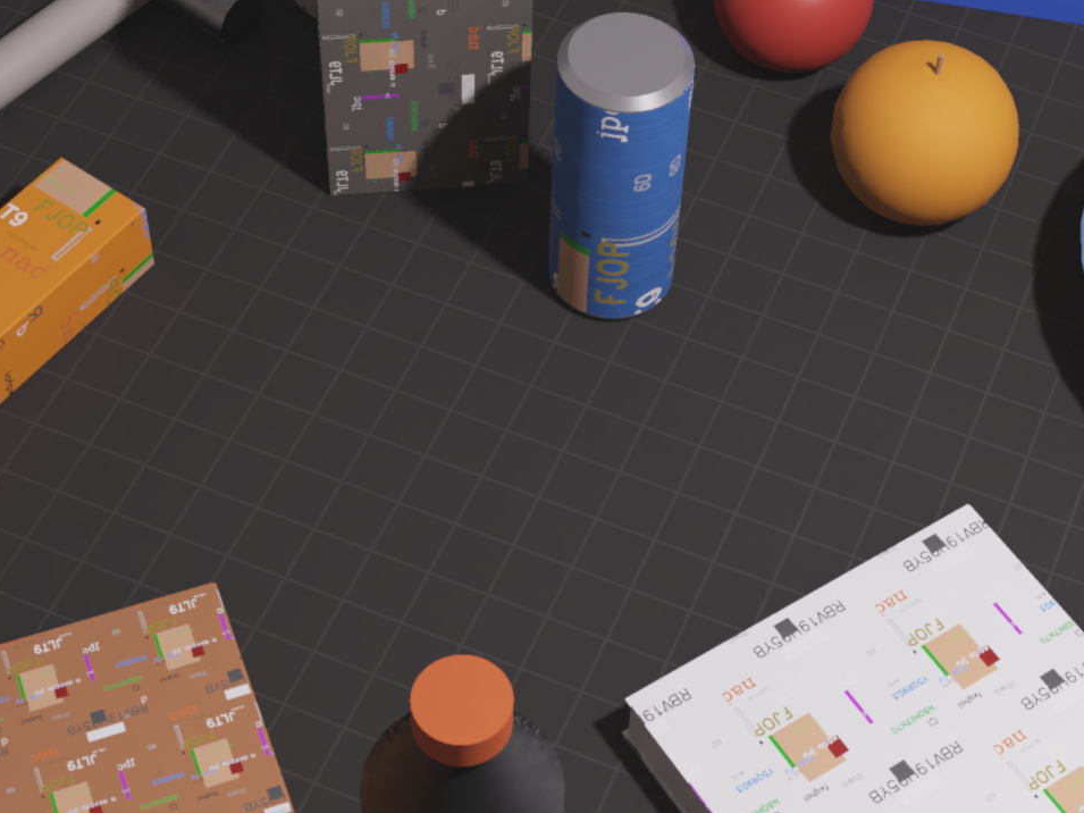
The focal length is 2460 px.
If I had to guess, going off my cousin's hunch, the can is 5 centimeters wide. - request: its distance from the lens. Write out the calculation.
Actual span: about 5.2 cm
Endpoints: (553, 163), (684, 168)
Span in the image = sqrt((684 - 553)^2 + (168 - 163)^2) = 131 px
Distance = focal length * actual span / span in the image = 2460 * 5.2 / 131 = 97.6 cm
